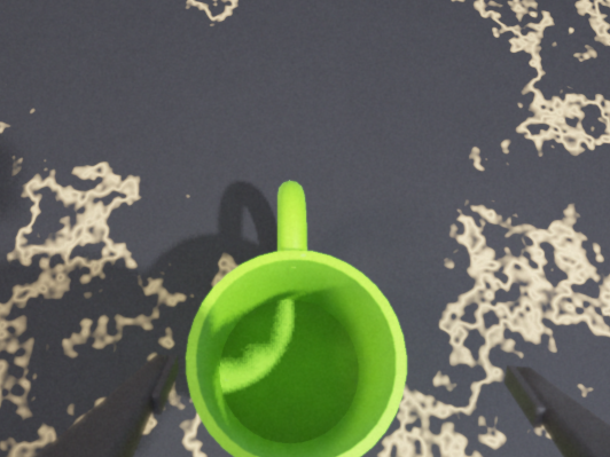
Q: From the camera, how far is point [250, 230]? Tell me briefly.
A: About 243mm.
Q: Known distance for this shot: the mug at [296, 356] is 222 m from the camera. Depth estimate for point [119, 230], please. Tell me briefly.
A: It's 239mm away.
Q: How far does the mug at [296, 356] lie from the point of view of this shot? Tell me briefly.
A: 222 m can't be right. It looks like about 222mm.
